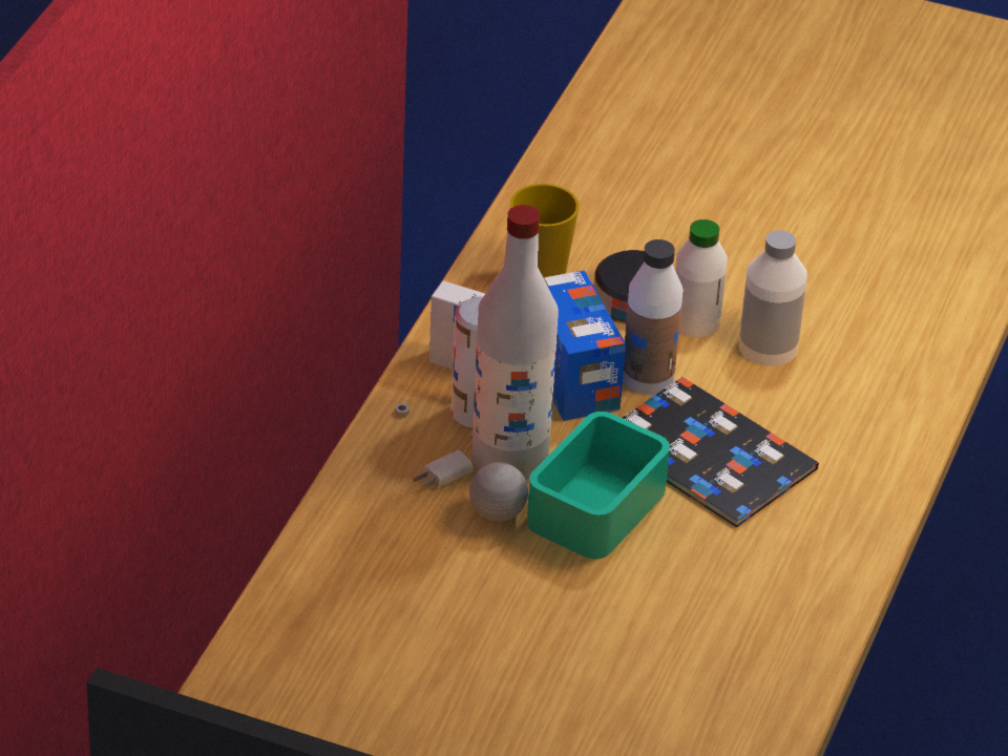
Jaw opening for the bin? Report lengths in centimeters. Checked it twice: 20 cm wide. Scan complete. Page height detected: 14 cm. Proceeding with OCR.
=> 20
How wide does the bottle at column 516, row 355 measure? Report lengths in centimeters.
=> 10
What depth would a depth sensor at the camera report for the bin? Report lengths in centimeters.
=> 455
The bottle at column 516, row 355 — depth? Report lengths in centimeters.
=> 442
